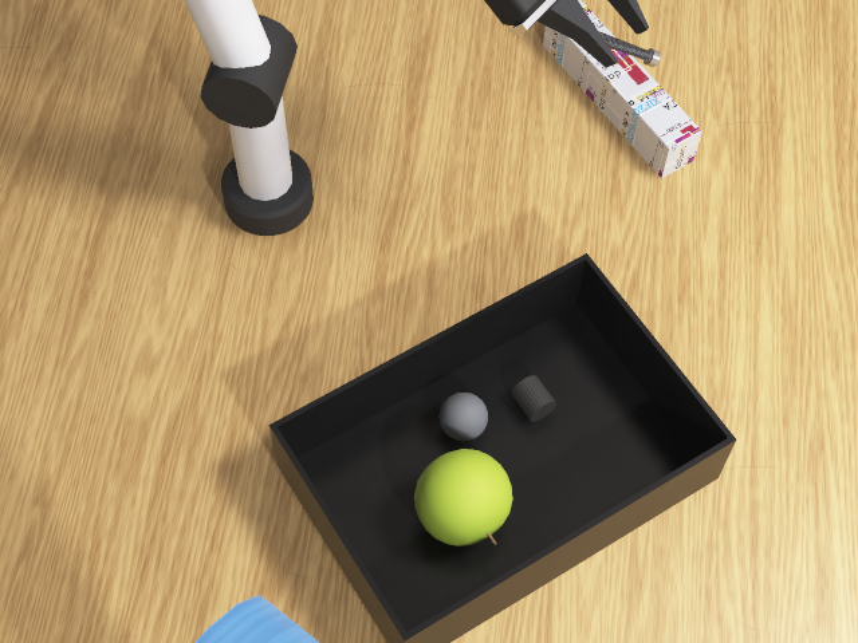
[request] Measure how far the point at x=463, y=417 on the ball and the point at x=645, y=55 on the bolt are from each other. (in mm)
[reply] Estimated: 319mm.
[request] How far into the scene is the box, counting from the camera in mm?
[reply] About 1276mm from the camera.
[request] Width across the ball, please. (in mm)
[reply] It's about 38mm across.
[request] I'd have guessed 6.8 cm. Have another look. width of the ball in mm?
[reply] Probably around 38mm.
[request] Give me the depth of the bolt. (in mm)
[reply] I'd say 1004mm.
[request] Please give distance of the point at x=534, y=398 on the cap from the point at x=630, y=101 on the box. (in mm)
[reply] They're about 311mm apart.
